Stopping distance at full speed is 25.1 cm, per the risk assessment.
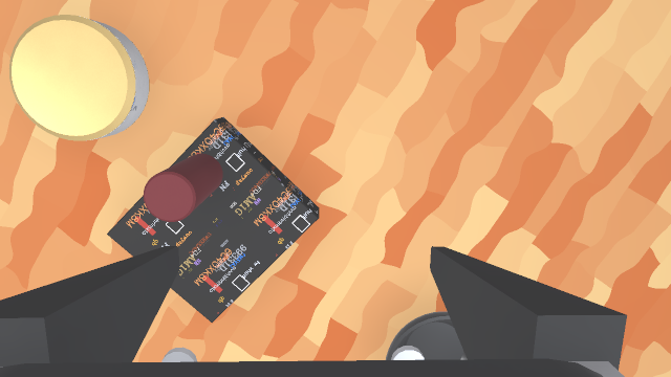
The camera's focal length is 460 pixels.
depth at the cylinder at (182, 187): 25.7 cm
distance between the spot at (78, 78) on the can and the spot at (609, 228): 42.6 cm
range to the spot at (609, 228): 38.8 cm
